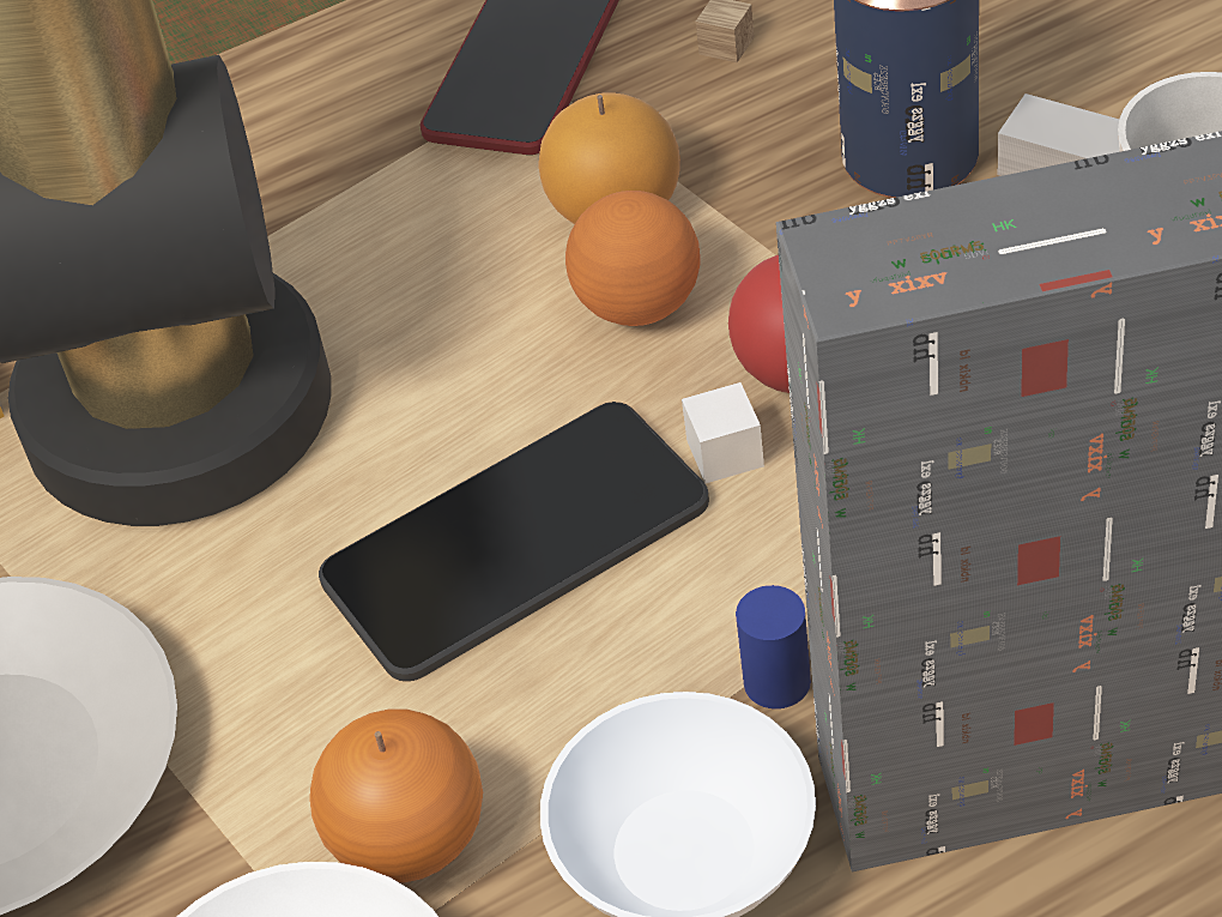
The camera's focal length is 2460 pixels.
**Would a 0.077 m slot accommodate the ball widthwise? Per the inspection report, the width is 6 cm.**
yes

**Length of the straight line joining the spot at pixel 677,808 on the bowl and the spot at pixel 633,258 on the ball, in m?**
about 0.264 m

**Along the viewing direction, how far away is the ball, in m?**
about 1.095 m

